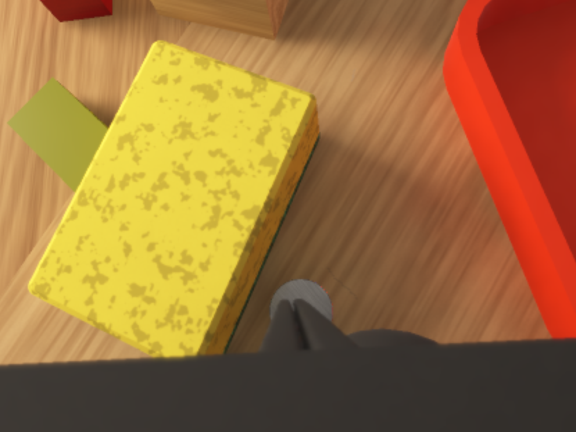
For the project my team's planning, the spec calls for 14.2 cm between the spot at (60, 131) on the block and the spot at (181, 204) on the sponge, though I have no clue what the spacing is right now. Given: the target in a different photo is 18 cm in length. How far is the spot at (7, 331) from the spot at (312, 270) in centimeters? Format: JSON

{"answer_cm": 12.3}

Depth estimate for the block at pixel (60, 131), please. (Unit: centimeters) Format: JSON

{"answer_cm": 21.1}

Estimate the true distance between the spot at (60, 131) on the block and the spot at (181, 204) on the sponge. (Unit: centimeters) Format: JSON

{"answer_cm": 6.9}

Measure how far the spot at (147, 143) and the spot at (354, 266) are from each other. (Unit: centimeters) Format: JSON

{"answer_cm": 8.8}

